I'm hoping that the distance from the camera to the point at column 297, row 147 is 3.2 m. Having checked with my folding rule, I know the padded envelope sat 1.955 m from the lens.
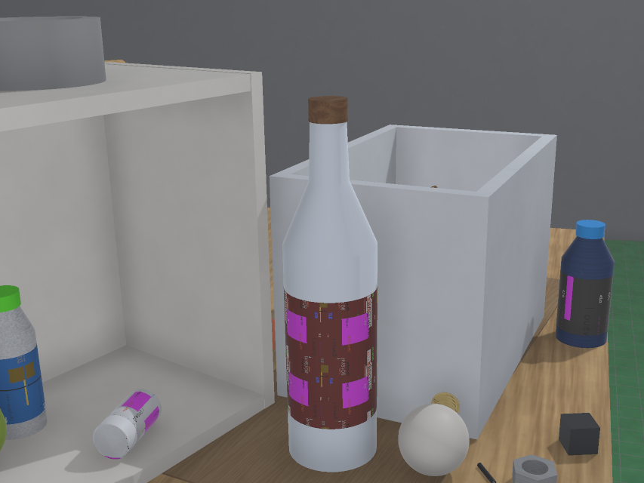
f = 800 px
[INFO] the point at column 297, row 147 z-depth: 3.492 m.
